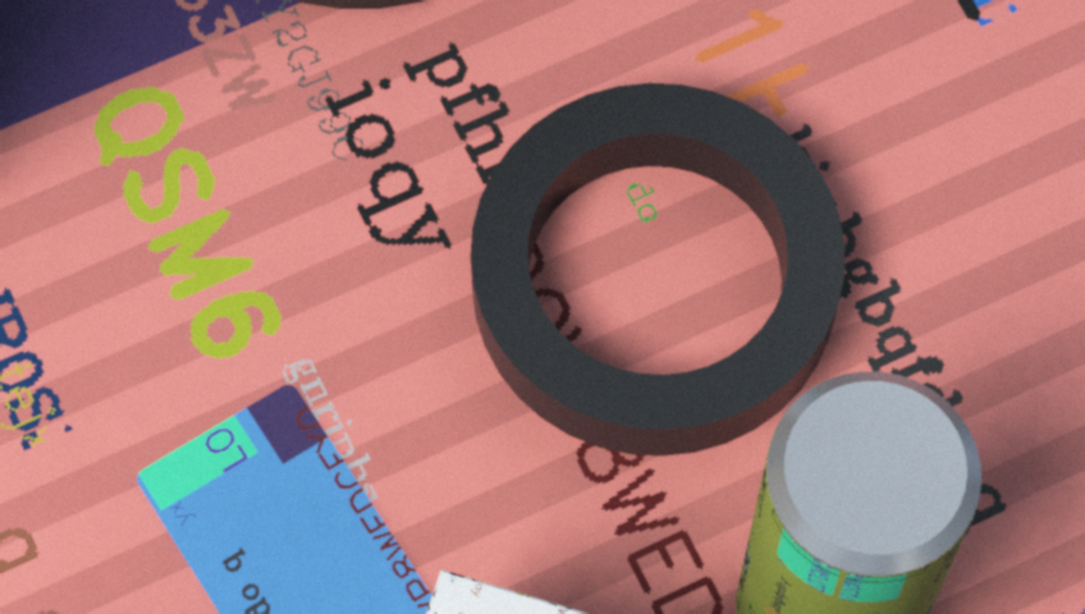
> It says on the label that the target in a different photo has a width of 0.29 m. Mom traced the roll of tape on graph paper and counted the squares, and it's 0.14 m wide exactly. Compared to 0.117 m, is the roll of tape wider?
Yes
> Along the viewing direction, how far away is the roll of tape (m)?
The depth is 1.158 m.
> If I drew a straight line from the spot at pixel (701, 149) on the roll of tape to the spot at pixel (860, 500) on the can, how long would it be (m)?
I get 0.243 m.
